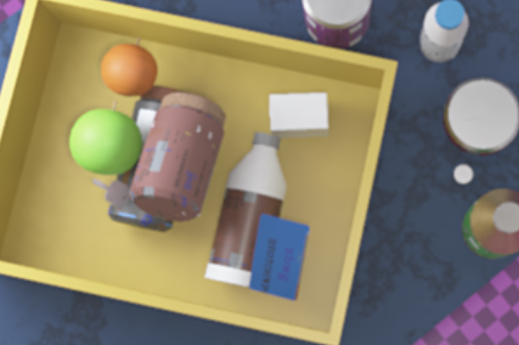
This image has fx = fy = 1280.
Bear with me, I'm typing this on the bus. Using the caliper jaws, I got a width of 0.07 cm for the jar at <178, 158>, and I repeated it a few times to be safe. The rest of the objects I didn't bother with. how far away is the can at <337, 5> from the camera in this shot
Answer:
1.37 m.
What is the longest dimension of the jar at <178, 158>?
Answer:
0.13 m.
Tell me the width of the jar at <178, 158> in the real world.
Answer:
I think there's been a mix-up: it looks like 0.07 m, not 0.07 cm.
